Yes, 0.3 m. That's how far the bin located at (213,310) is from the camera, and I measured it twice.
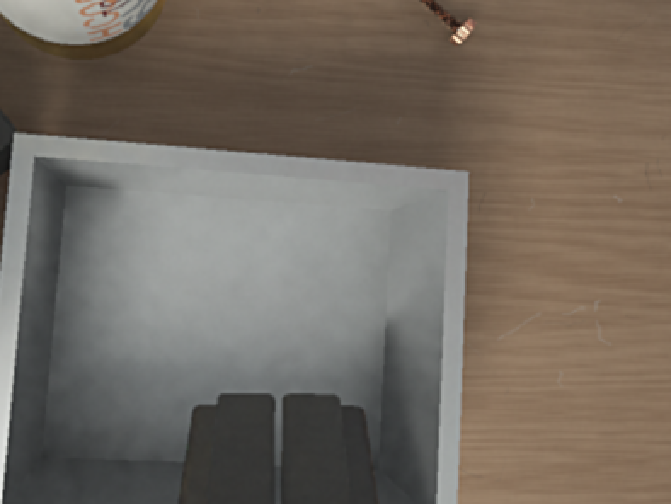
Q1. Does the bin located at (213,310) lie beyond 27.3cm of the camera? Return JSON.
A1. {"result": true}

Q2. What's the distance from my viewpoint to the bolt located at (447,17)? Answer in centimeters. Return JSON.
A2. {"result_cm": 32.5}

